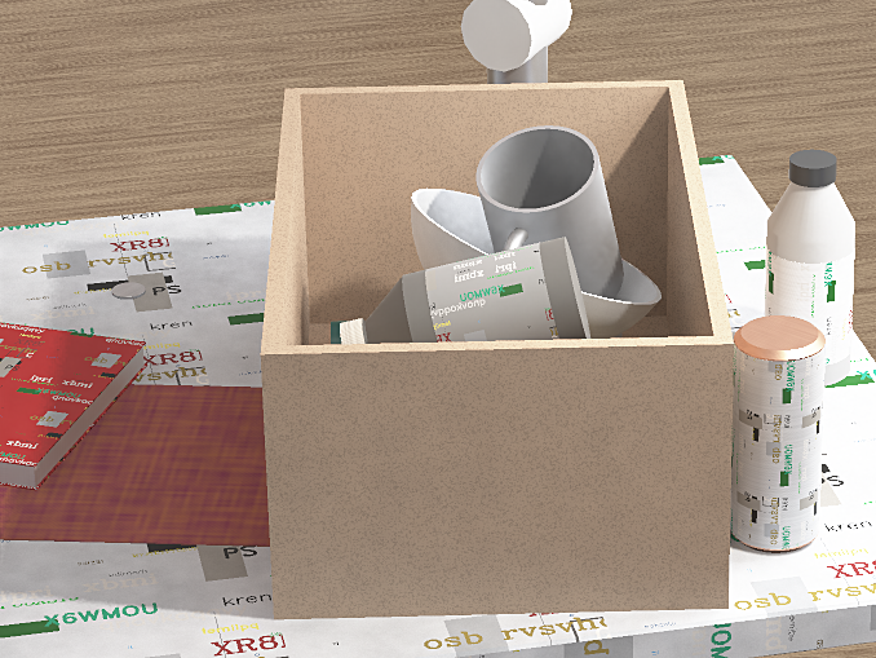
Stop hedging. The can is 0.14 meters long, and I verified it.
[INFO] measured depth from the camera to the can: 1.9 meters
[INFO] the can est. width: 0.05 meters
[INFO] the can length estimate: 0.14 meters
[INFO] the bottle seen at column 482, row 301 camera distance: 1.88 meters
